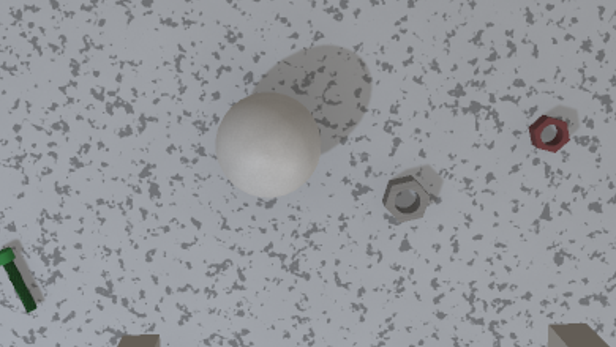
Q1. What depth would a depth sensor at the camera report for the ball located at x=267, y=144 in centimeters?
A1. Roughly 23.4 centimeters.

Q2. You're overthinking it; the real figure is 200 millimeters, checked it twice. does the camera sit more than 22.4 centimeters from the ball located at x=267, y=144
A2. no

